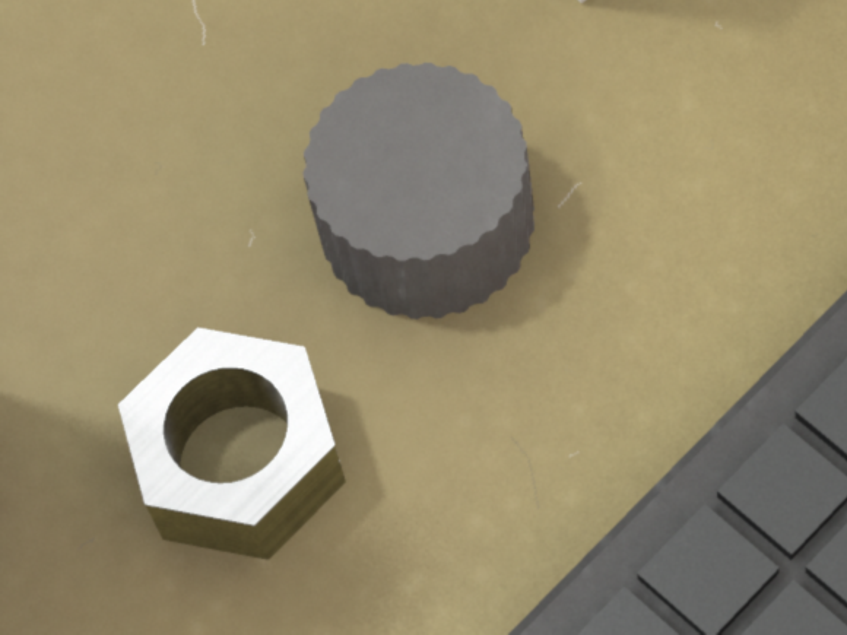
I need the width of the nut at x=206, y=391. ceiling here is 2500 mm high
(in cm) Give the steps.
Depth: about 45.4 cm
Endpoints: (137, 473), (324, 416)
Span in pixels = sqrt((324 - 137)^2 + (473 - 416)^2) = 195 px
Focal length: about 2770 px
Actual span = depth * span in pixels / focal length = 45.4 * 195 / 2770 = 3.2 cm
